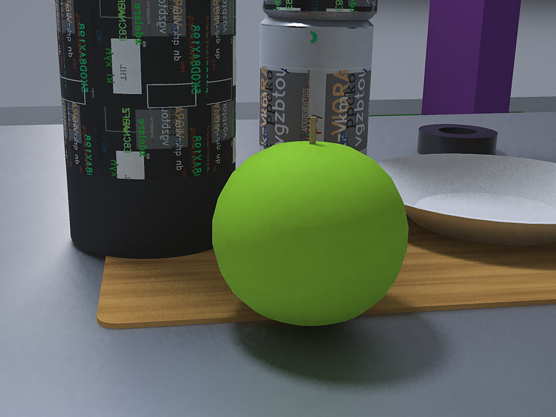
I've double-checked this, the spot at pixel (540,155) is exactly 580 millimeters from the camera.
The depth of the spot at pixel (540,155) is 580 millimeters.
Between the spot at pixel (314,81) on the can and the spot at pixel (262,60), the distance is 40 millimeters.
